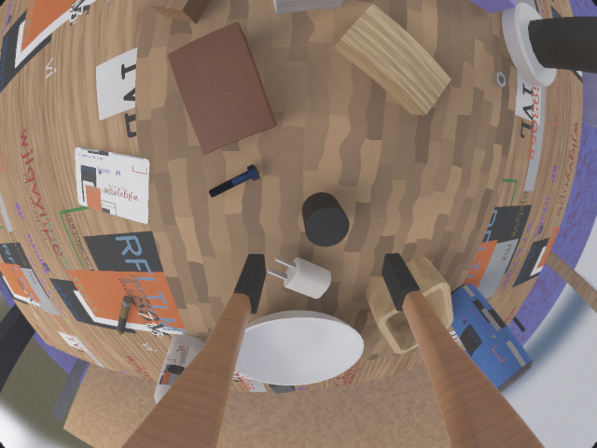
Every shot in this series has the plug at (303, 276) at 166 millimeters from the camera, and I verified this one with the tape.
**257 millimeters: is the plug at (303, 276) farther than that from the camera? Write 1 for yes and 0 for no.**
0

